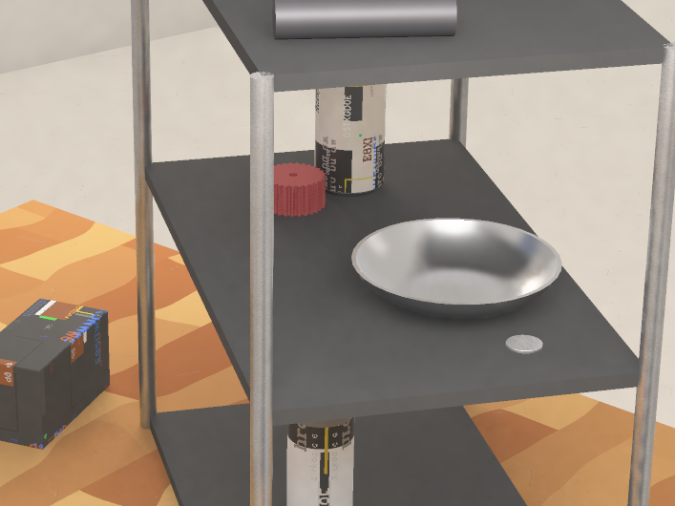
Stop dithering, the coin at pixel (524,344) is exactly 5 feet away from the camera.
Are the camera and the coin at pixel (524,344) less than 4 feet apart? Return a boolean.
false
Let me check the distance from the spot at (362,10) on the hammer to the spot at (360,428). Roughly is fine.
2 feet
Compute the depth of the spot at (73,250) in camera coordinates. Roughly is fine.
7 feet
